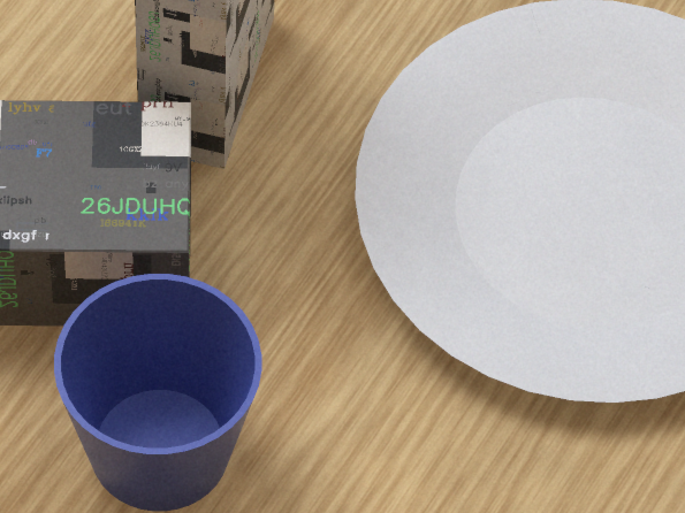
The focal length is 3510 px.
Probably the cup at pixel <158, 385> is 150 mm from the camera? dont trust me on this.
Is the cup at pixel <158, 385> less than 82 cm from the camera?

No

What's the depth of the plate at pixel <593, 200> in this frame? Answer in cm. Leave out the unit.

164

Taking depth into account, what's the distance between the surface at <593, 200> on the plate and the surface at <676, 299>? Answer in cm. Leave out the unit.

6

